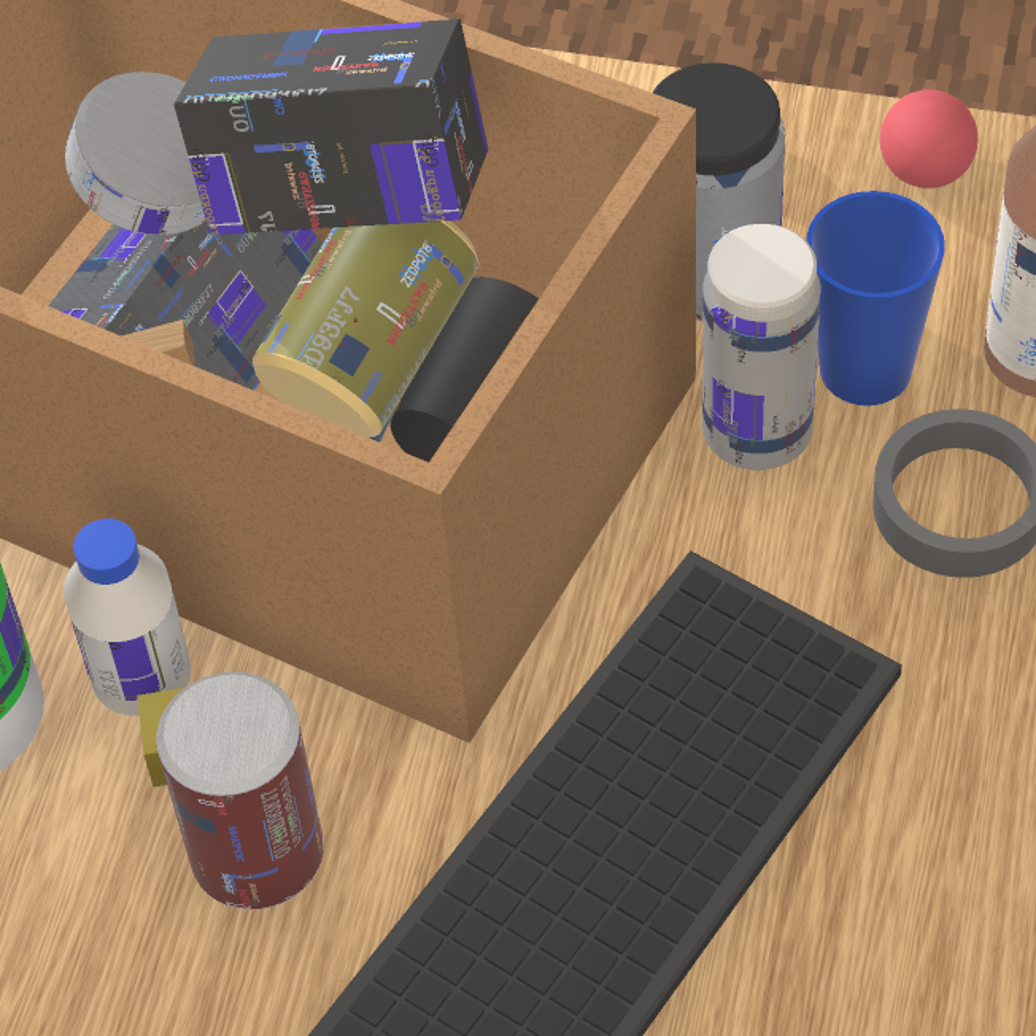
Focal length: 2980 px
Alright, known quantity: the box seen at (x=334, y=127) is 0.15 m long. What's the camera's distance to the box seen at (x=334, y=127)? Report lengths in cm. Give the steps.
True size = 15.0 cm (given)
Opposite edges: (184, 139), (480, 117)
Apparent size = √((480 − 184)² + (139 − 117)²) = 297 px
Distance = focal length × true size ÷ apparent size = 2980 × 15.0 ÷ 297 = 150.5 cm
